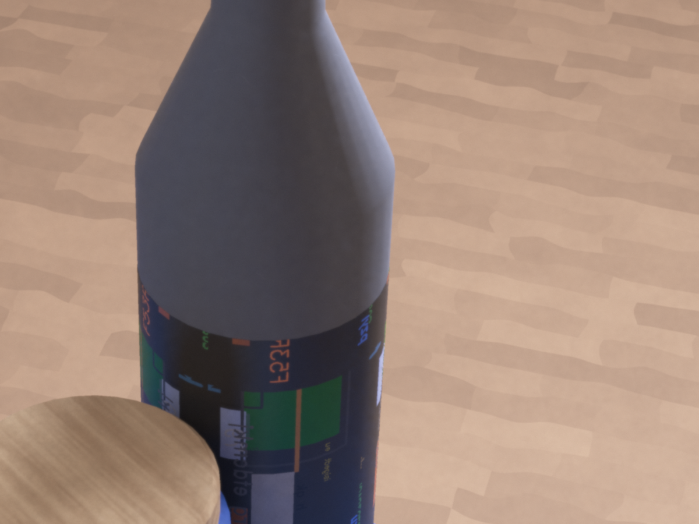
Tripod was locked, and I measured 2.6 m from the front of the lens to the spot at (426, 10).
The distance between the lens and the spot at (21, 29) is 2.53 m.
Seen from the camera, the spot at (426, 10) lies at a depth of 2.6 m.
